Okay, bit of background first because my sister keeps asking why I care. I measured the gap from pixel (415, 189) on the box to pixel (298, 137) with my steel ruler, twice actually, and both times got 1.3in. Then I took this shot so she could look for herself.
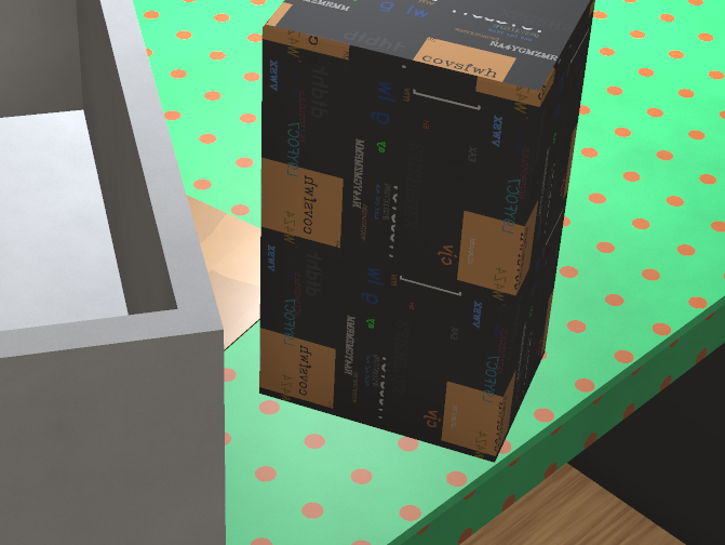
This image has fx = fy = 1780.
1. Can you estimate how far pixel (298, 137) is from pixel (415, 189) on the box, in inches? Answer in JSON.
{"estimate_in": 1.3}
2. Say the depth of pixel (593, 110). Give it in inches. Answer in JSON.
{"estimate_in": 25.3}
